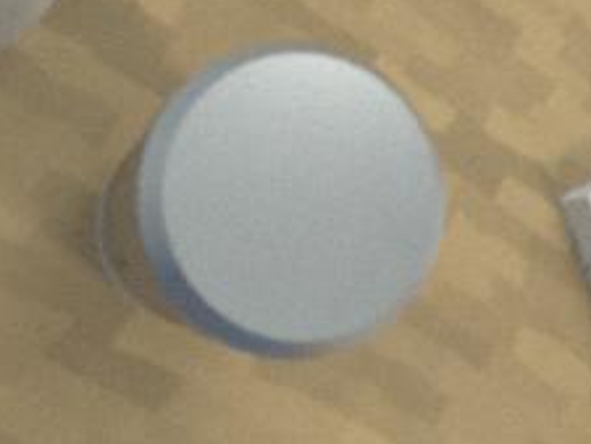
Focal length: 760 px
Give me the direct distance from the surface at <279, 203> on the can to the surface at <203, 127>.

about 21 millimeters

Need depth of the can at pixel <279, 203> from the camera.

about 153 millimeters

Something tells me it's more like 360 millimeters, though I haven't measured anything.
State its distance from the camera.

about 153 millimeters

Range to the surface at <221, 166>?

about 150 millimeters

